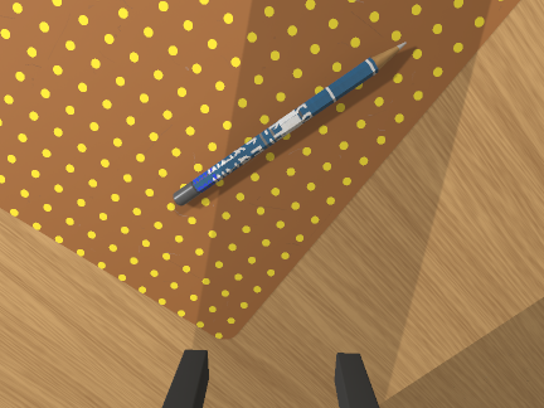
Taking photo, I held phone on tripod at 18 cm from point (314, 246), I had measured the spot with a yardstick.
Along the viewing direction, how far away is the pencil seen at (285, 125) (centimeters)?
~15.7 cm.
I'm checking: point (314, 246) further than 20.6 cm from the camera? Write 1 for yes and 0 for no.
0
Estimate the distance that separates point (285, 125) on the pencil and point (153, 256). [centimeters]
~8.6 cm.
